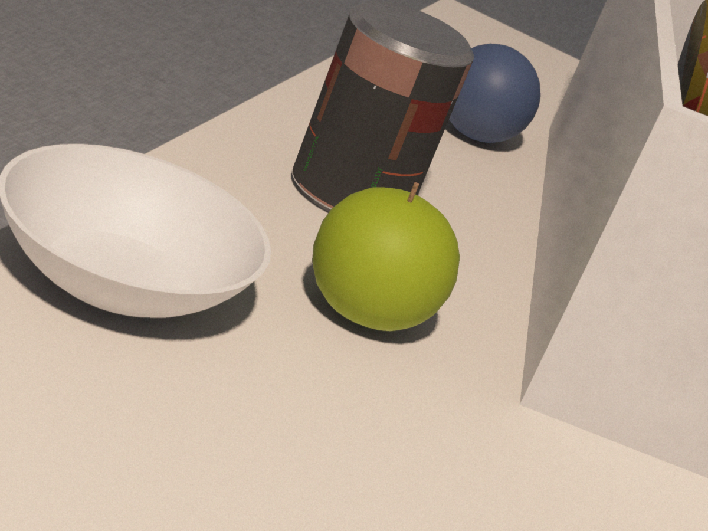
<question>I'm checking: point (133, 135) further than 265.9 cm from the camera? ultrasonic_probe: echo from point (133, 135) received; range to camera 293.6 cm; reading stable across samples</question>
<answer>yes</answer>
